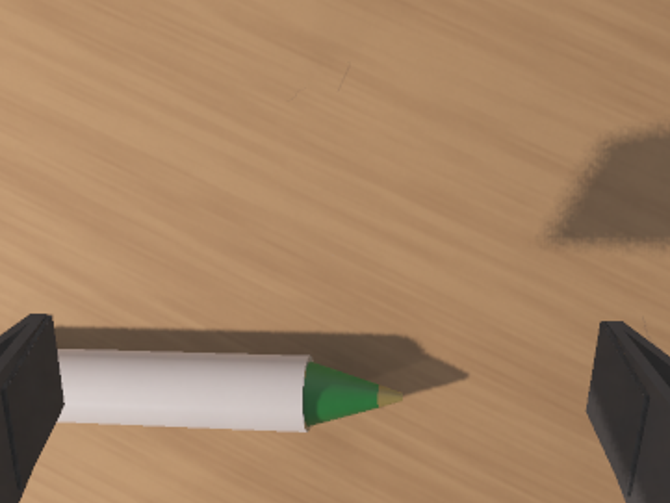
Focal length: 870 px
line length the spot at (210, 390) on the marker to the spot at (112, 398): 2.1cm
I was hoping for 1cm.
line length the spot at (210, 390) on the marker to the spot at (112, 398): 2.1cm
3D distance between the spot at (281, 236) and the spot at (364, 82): 3.7cm
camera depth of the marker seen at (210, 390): 17.4cm
